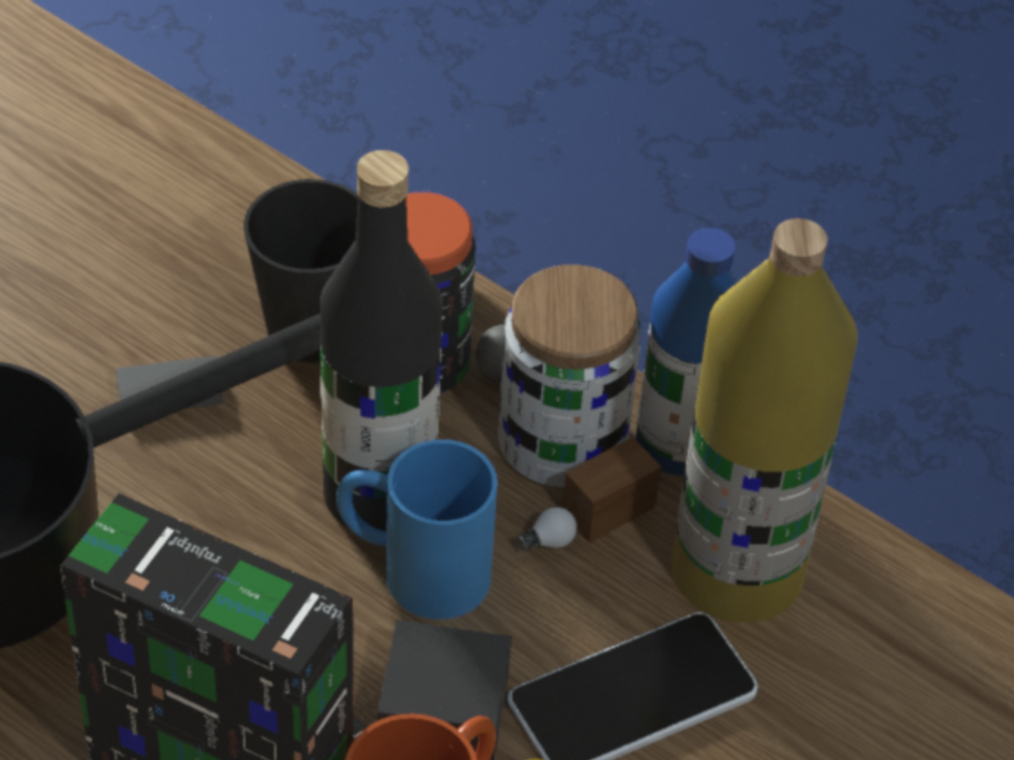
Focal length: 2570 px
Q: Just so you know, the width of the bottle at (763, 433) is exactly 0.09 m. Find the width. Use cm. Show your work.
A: Real size ≈ 9.0 cm (your figure)
Answer: 9.0 cm
